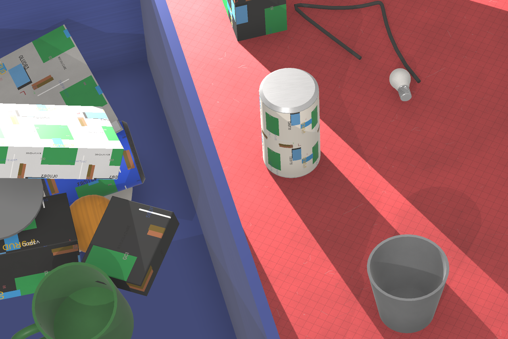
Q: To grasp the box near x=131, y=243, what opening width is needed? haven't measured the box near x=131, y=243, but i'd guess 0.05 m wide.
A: 0.08 m
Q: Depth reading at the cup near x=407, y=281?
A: 2.11 m
